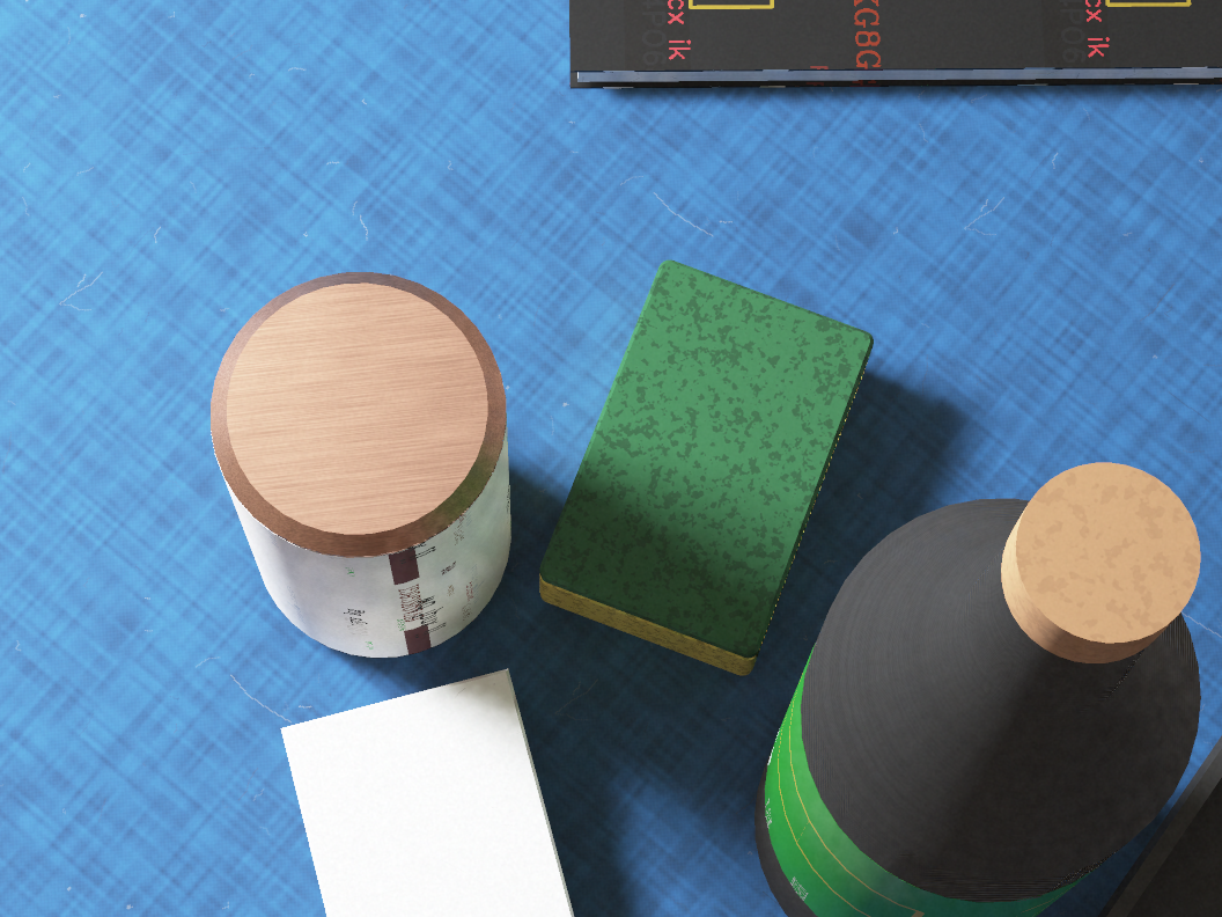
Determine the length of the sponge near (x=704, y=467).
about 9.3 centimetres
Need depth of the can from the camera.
about 70.1 centimetres
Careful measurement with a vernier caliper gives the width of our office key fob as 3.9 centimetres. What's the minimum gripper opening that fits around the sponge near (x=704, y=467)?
about 5.8 centimetres
